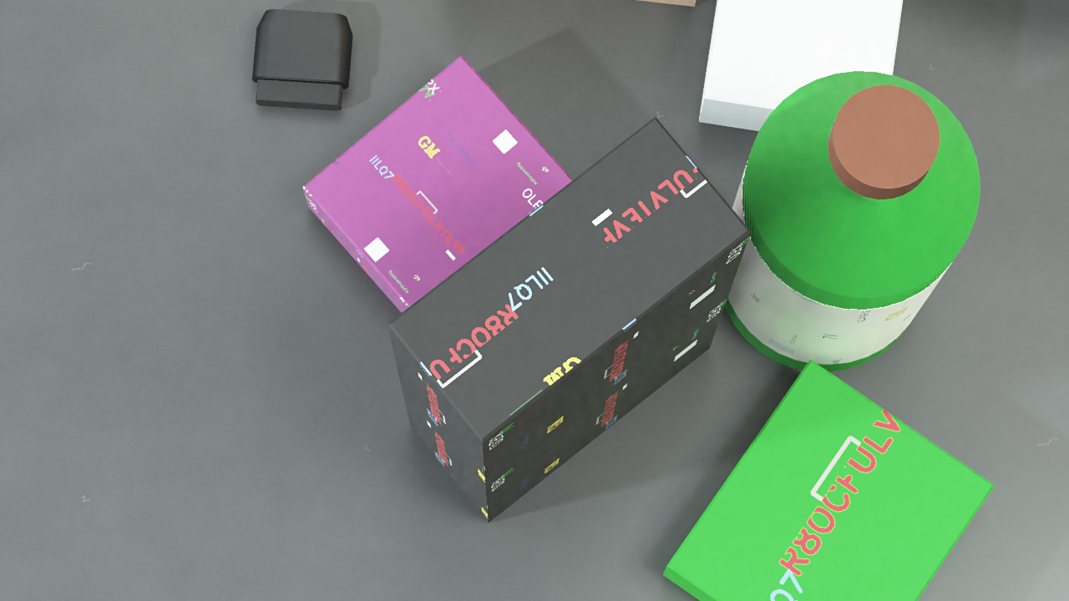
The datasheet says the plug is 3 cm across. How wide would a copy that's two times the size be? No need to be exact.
6 cm
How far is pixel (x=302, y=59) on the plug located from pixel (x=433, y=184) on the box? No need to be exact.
approx. 6 cm
